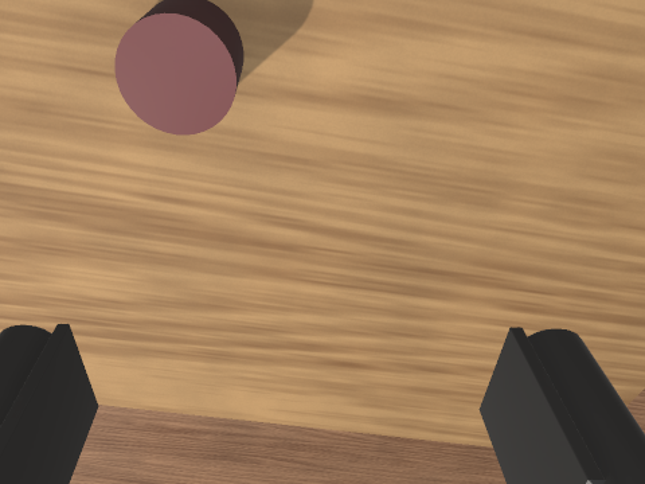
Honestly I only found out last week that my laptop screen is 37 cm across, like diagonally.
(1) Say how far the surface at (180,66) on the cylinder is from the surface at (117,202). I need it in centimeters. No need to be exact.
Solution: 8
